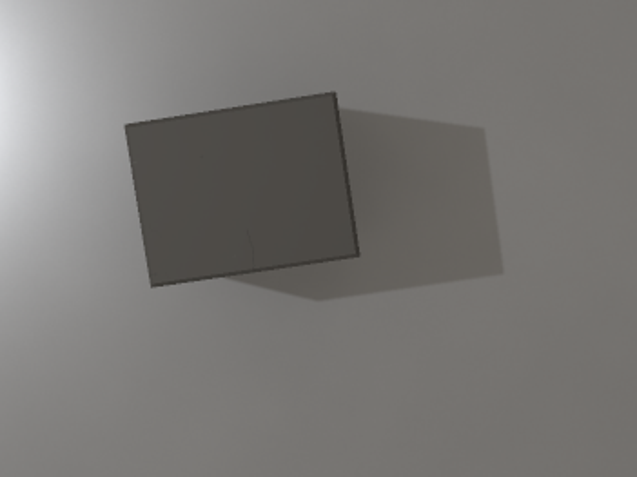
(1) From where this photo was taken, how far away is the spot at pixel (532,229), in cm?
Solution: 20.9 cm
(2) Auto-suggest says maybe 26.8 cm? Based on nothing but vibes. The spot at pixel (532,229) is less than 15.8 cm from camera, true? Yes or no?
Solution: no
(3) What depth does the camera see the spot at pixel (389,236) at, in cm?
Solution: 20.9 cm
